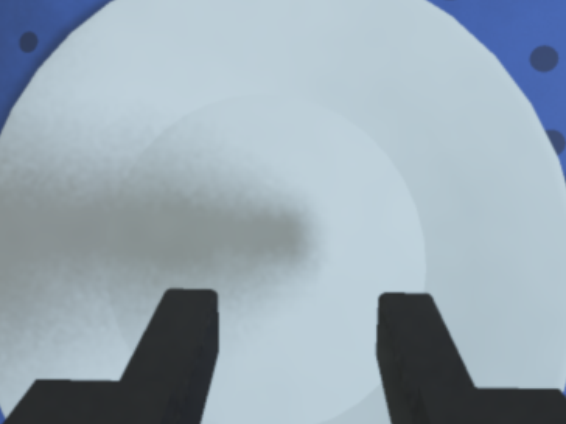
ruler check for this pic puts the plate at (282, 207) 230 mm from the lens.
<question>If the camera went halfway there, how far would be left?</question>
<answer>115 mm</answer>
